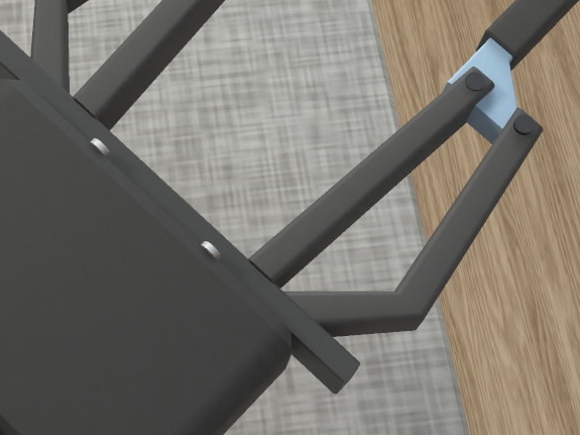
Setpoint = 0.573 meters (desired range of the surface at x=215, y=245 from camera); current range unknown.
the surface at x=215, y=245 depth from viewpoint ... 0.323 meters
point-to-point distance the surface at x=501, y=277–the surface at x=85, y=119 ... 1.203 meters
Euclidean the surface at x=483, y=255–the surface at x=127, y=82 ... 1.206 meters
